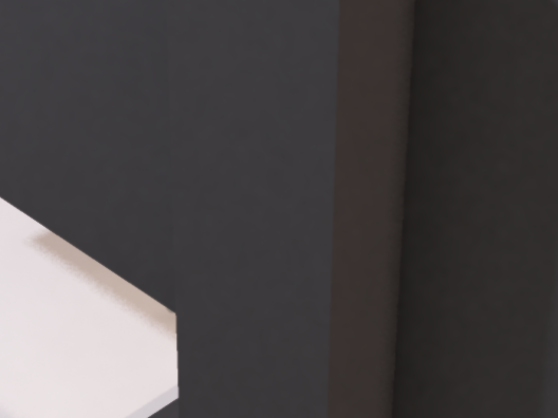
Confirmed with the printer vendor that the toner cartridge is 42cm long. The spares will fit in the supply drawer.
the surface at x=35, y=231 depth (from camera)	80cm
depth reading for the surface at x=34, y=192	63cm
